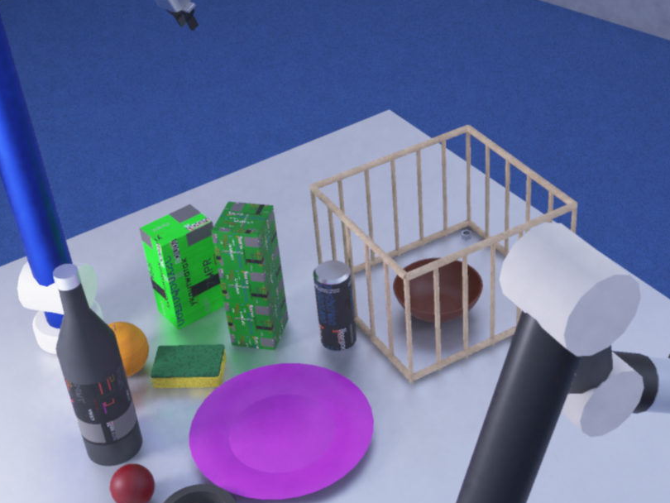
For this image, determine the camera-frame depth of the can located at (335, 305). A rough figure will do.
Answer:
Roughly 1.6 meters from the viewpoint.
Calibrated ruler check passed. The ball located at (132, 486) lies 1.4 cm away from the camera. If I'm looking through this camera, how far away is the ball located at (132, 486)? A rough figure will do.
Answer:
That 1.4 cm doesn't fit this picture. I'd estimate 1.4 meters.
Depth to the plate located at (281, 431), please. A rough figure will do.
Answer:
The plate located at (281, 431) sits about 1.5 meters away.
